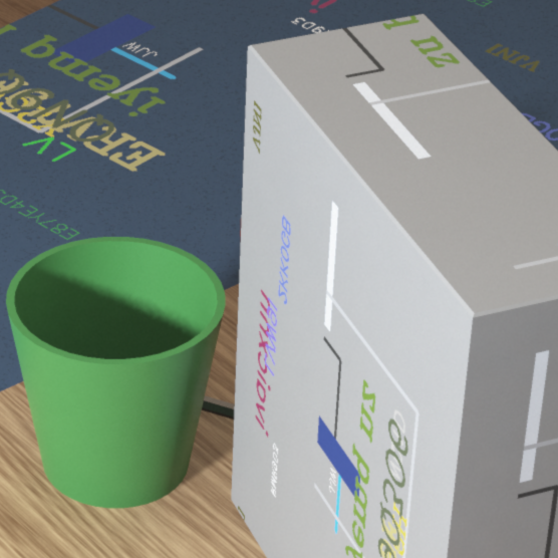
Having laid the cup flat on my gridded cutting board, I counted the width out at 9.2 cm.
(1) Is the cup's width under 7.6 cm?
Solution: No.
